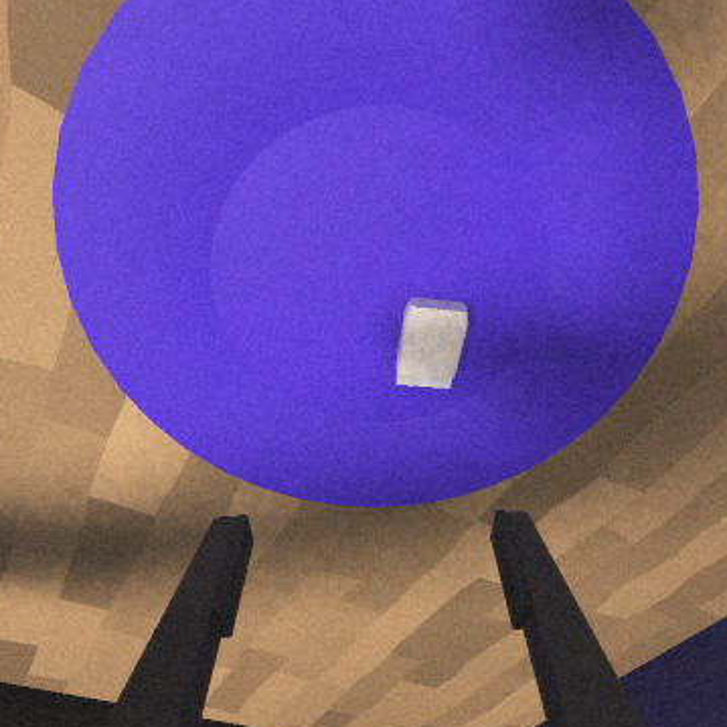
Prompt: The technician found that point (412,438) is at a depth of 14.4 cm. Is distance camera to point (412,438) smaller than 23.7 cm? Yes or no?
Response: yes

